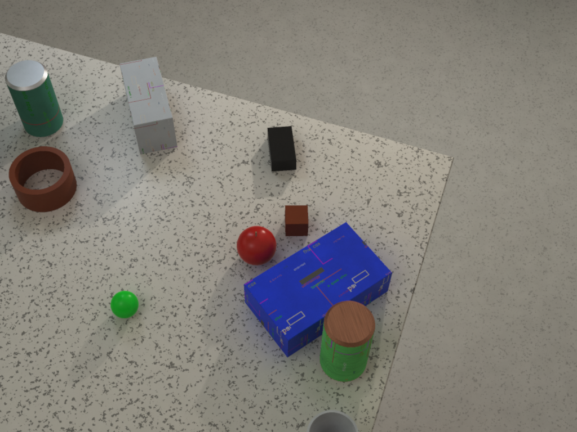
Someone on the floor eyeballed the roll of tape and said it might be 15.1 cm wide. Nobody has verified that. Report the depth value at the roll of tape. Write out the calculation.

Physical size ≈ 9.2 cm
Edges: (14, 189), (72, 169)
Size in the image = √((72 - 14)² + (189 - 169)²) = 61 px
Focal length ≈ 790 px
Distance from the camera = focal length · physical size / size in the image = 790 · 9.2 / 61 = 119.1 cm
